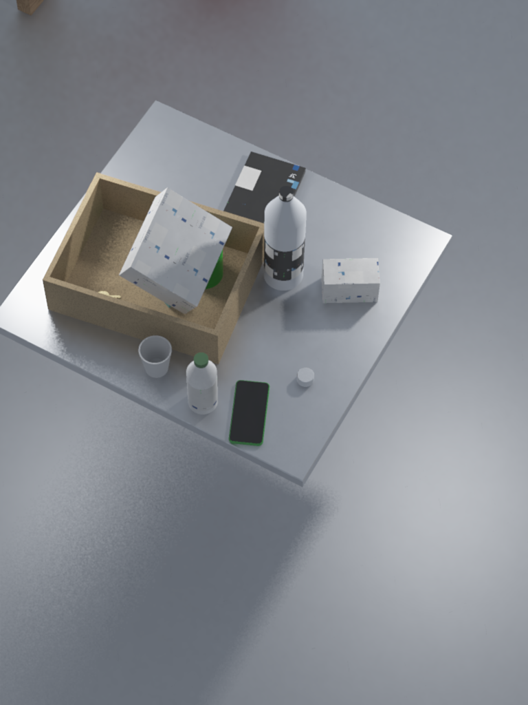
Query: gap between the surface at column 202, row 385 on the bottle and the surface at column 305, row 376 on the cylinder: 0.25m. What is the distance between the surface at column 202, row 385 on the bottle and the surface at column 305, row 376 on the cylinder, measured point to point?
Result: 0.25m.
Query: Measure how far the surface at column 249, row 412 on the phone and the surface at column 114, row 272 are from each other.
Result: Roughly 0.46m.
